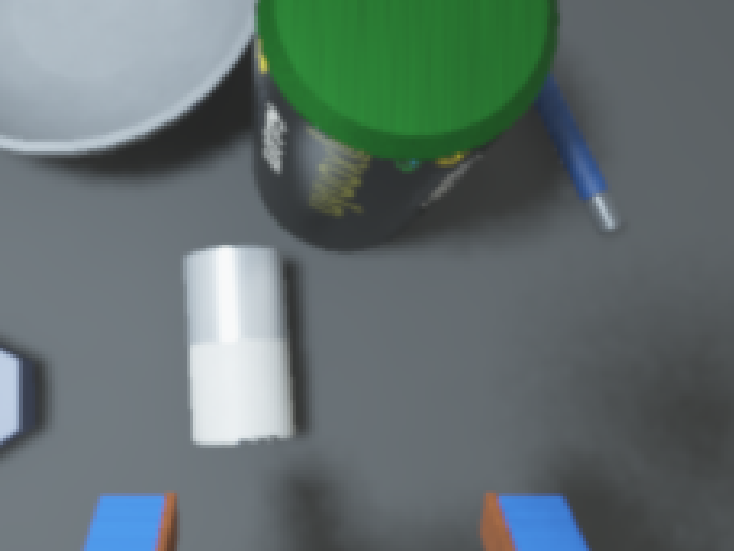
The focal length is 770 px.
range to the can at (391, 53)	162 mm
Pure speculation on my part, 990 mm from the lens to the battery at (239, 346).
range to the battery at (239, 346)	236 mm
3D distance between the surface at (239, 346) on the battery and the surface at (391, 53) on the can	110 mm
